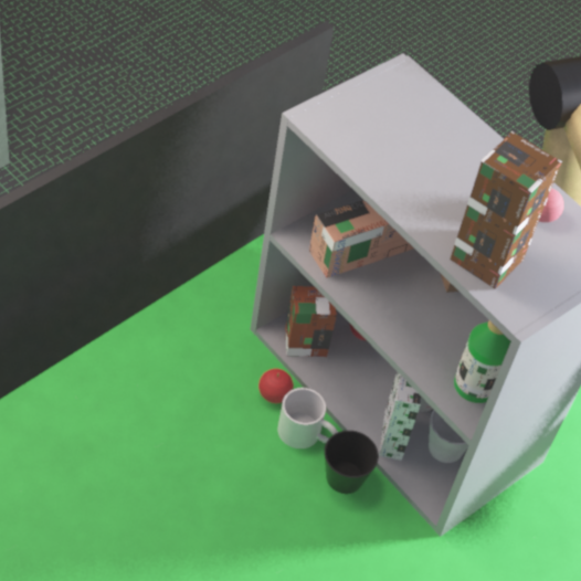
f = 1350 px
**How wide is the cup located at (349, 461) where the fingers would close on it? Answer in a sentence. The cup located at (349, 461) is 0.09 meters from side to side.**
You said it's 0.09 meters.

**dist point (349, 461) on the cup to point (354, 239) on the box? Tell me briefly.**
Straight line: 0.4 meters.

